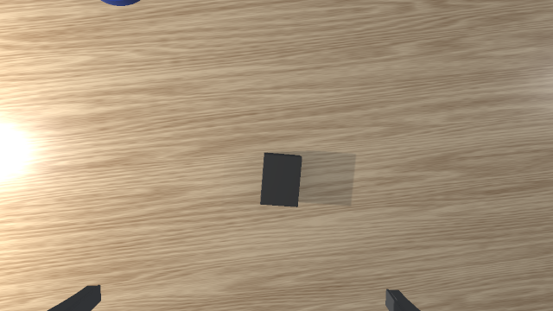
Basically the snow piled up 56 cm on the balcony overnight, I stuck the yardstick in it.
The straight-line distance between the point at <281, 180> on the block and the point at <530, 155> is 33 cm.
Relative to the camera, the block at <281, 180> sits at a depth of 42 cm.
